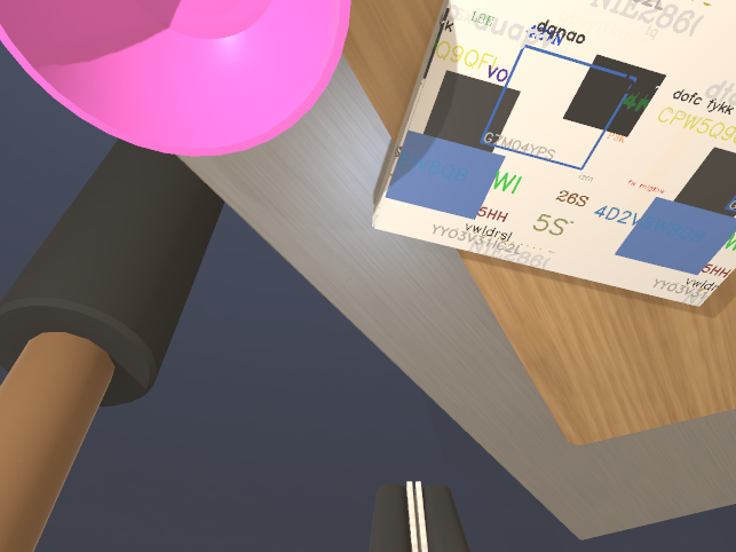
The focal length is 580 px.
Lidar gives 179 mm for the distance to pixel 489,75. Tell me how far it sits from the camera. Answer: 179 mm
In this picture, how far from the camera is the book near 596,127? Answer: approximately 189 mm
